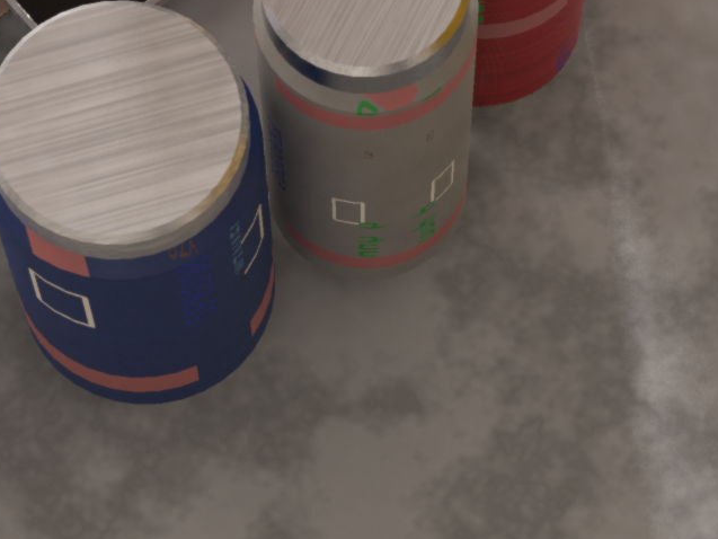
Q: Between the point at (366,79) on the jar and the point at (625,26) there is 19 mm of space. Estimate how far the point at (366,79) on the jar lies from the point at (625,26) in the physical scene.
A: Roughly 19.1 cm. The 19 mm figure must have the wrong number or unit.
